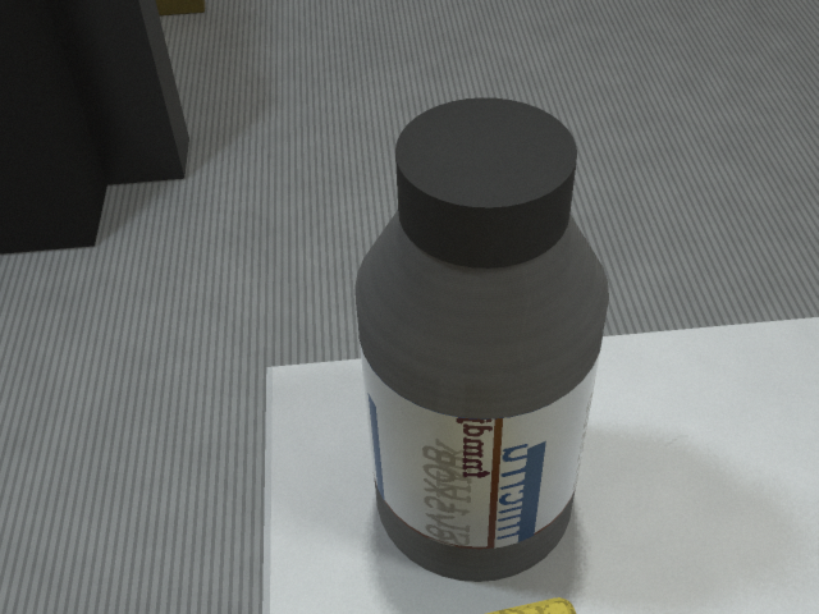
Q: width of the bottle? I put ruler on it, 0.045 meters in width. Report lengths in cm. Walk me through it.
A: Actual span = 4.5 cm (your figure)
No estimate is needed, so the answer is 4.5 cm.
